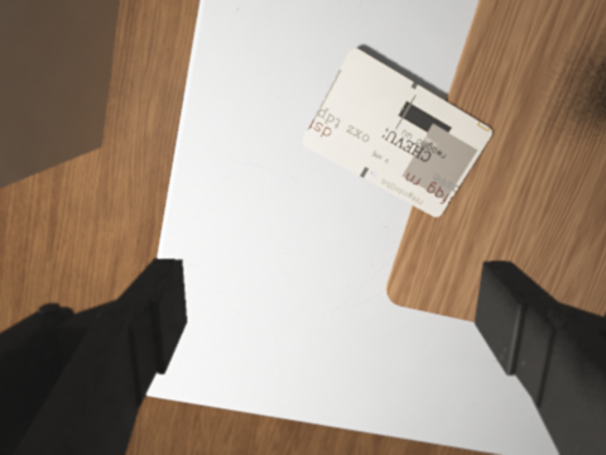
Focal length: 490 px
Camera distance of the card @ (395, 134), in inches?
It's about 10in away.
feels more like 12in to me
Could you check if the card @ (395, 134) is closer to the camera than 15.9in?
Yes
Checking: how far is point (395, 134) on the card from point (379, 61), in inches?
1.5in
